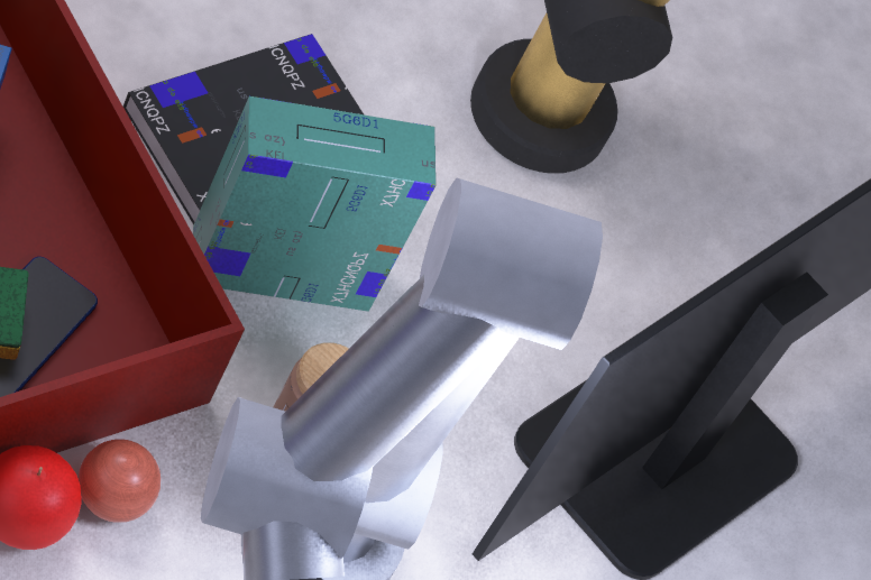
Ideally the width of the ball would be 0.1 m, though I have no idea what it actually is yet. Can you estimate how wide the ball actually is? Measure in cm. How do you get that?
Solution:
Depth ≈ 250.2 cm
Endpoints: (80, 485), (159, 475)
Apparent size = √((159 - 80)² + (485 - 475)²) = 80 px
Focal length ≈ 3140 px
Actual size = depth · apparent size / focal length = 250.2 · 80 / 3140 = 6.4 cm
